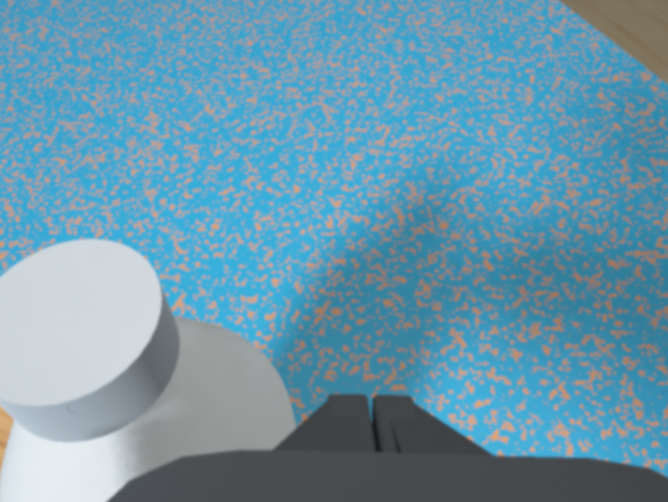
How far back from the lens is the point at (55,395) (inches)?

4

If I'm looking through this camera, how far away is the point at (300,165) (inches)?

14

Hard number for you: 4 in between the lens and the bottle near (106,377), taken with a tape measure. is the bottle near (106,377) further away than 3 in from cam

Yes

